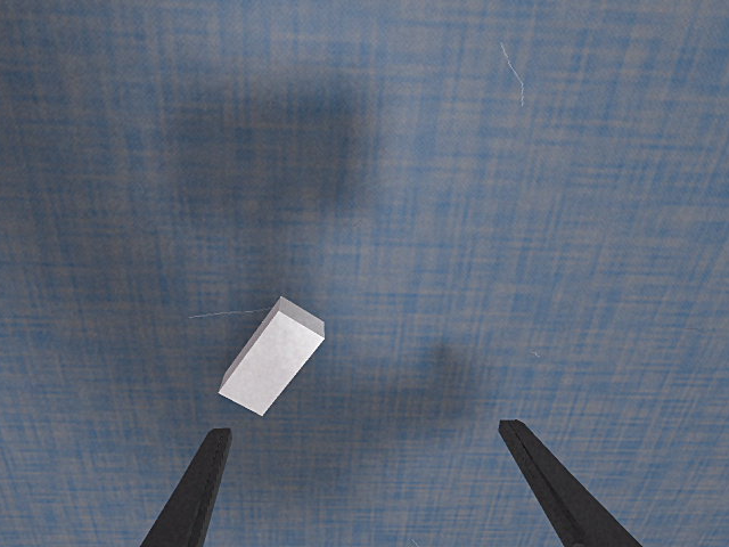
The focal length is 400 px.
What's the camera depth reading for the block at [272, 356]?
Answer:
15 centimeters from the camera.
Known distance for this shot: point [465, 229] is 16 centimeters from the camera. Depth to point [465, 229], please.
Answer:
That's 16 centimeters.
